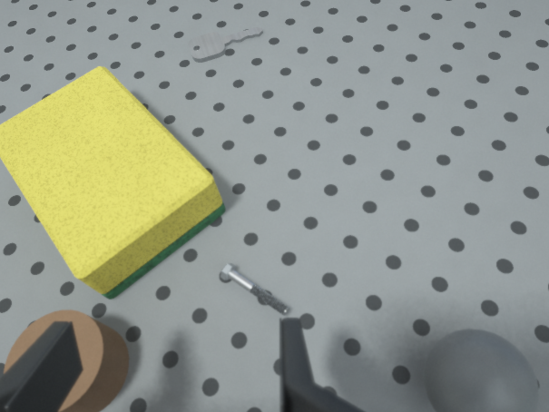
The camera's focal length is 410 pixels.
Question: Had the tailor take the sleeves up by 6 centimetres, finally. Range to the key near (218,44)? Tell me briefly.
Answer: Somewhere near 23.5 centimetres.

